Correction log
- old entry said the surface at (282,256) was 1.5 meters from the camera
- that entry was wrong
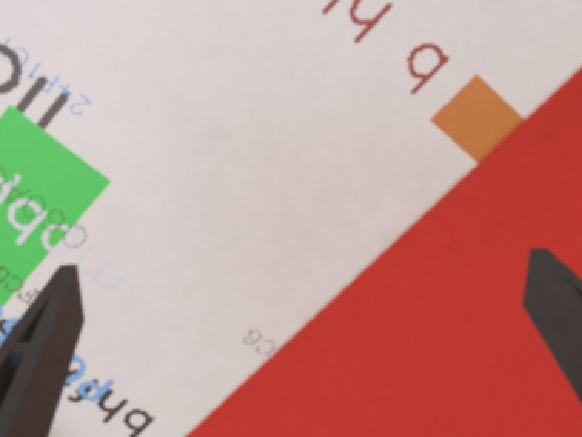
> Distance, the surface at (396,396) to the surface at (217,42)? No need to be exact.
0.95 meters
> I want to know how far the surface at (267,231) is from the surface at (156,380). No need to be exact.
0.07 meters
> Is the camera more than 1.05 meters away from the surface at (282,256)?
no
